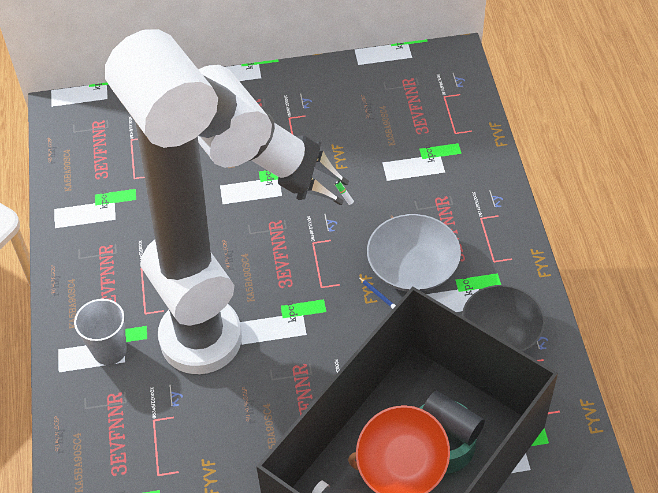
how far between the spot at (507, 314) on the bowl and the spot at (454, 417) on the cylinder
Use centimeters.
28
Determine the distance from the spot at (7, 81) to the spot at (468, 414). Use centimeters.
229
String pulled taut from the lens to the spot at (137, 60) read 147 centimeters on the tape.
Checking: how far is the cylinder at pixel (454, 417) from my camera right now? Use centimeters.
177
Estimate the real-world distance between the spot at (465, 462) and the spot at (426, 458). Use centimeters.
11
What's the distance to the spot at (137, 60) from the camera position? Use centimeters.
147
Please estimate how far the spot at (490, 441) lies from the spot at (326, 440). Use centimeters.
26
